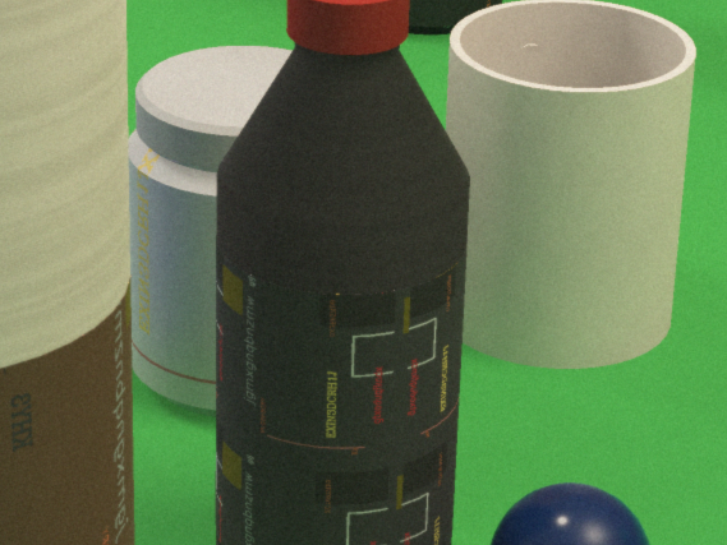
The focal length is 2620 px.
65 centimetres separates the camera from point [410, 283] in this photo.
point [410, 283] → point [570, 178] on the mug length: 15.8 centimetres
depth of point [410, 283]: 65 centimetres
